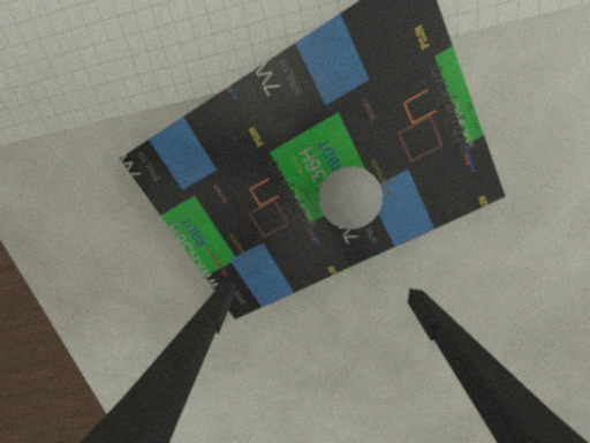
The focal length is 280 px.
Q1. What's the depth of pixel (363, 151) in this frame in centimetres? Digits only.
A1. 19.4

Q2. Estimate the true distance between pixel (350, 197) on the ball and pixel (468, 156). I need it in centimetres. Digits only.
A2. 9.3

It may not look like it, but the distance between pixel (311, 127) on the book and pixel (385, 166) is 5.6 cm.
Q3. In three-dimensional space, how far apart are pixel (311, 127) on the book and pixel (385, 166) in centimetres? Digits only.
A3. 5.6

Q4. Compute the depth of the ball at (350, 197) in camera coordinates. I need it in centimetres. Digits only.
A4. 16.1

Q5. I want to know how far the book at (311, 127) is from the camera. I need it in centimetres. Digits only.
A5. 18.7

